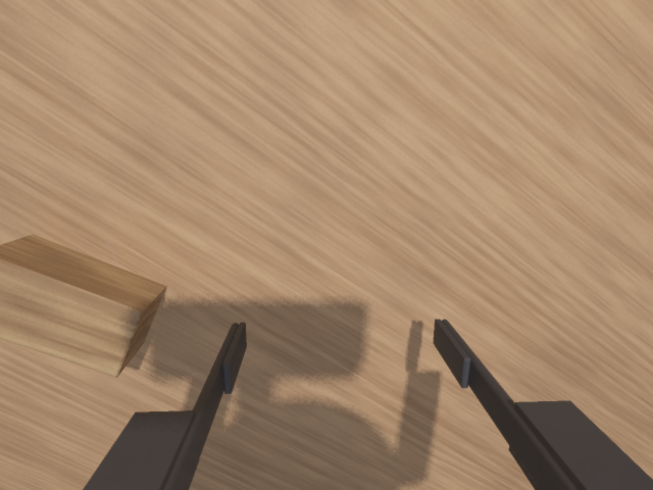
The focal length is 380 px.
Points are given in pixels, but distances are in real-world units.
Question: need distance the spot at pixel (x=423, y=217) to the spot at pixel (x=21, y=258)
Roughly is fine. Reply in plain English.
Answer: Roughly 6 inches.

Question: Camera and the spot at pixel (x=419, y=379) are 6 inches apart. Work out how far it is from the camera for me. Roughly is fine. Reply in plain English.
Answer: It's 6 inches.

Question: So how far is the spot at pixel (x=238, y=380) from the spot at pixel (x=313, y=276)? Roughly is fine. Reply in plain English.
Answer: I get 2 inches.

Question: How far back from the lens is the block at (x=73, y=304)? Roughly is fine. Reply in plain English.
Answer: 4 inches.

